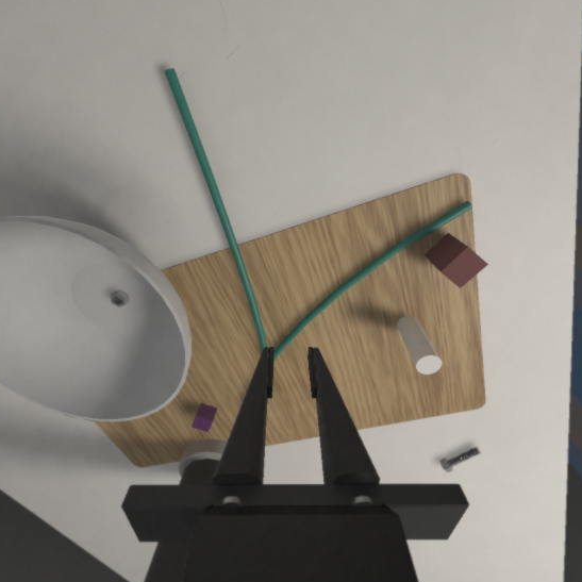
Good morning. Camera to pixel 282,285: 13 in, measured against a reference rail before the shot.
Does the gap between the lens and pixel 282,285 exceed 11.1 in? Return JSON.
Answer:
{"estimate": true}
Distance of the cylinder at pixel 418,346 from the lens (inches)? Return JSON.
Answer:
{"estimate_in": 11.6}
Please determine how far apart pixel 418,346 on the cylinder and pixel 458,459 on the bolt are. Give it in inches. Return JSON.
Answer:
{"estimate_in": 10.8}
